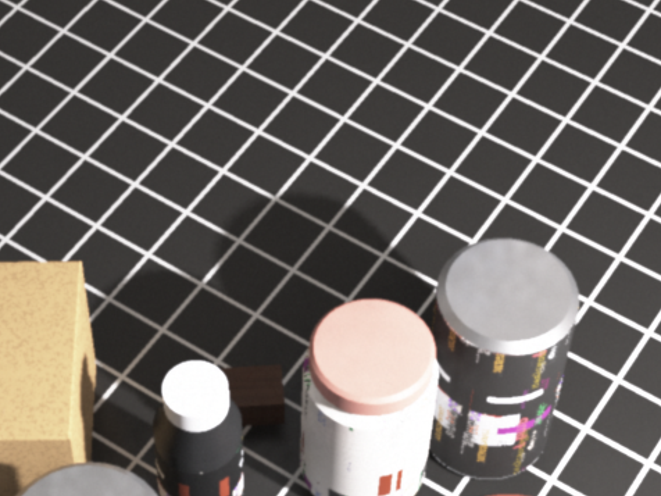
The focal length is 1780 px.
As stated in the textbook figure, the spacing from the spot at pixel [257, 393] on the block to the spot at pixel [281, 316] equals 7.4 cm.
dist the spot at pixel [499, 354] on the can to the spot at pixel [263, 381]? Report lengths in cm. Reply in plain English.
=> It comes to 17.1 centimetres.
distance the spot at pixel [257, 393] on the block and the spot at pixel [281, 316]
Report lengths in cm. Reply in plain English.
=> It comes to 7.4 centimetres.
